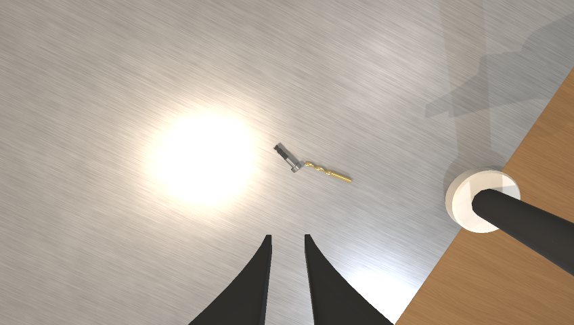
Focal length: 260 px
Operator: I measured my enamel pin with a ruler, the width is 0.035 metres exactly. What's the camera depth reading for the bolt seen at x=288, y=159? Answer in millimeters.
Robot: 362
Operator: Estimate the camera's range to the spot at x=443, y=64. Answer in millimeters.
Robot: 340
